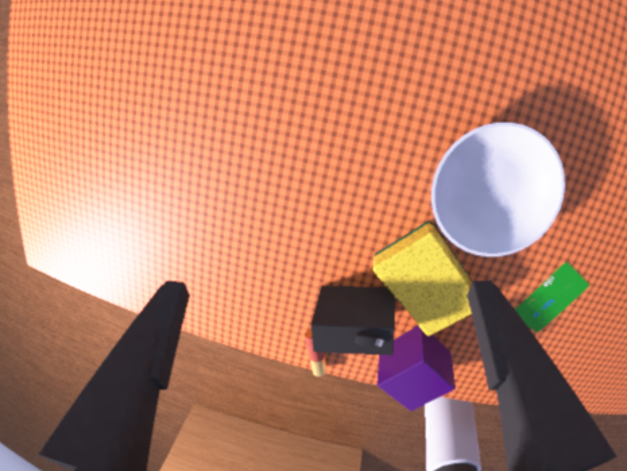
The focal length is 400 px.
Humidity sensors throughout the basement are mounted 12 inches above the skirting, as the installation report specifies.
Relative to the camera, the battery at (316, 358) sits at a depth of 18 inches.
